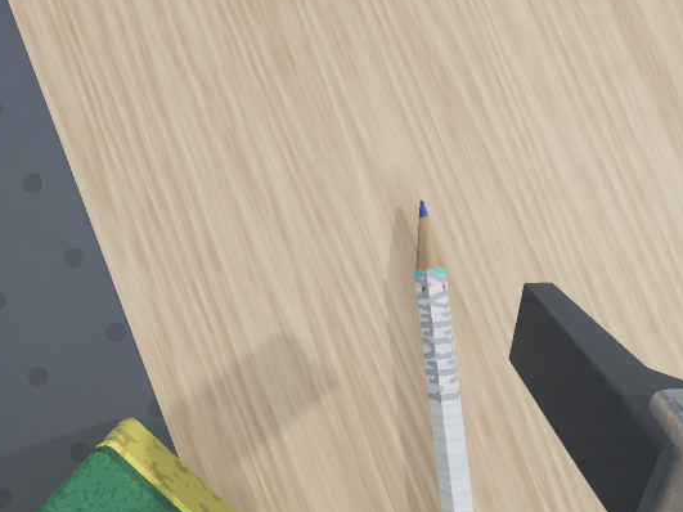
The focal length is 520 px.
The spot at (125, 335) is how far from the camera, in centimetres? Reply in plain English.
Roughly 12.1 centimeters from the viewpoint.
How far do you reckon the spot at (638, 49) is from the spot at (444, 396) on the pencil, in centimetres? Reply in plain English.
My estimate is 10.4 centimeters.
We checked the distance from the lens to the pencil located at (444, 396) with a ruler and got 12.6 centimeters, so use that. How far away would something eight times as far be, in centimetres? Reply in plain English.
It works out to 100.8 centimeters.
